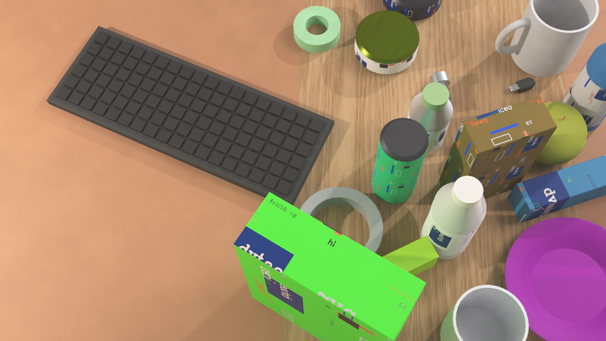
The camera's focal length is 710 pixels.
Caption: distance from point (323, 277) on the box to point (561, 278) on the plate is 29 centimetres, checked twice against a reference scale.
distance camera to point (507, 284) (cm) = 67.4
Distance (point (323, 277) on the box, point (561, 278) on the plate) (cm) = 29
